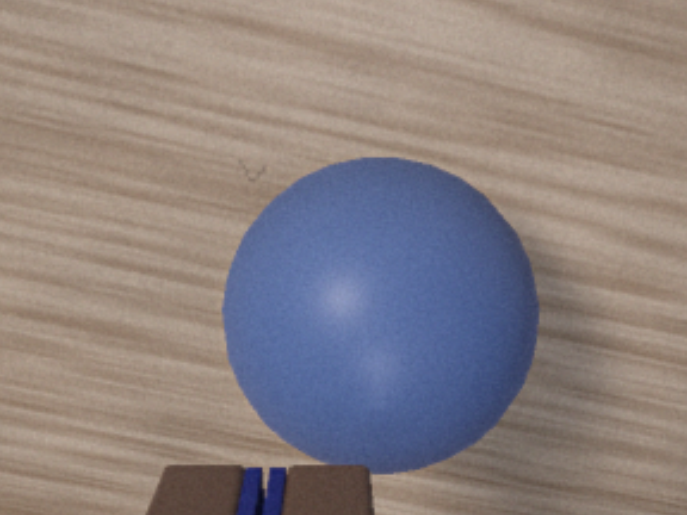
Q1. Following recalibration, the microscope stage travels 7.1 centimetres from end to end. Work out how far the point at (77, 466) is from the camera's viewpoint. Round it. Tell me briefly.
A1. Along the camera's viewing axis, the point at (77, 466) is 15 centimetres out.

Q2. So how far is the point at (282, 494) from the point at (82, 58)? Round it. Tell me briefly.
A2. A string stretched from the point at (282, 494) to the point at (82, 58) would measure 6 centimetres.

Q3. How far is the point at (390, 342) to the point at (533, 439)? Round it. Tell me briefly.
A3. The Euclidean distance from the point at (390, 342) to the point at (533, 439) measures 6 centimetres.

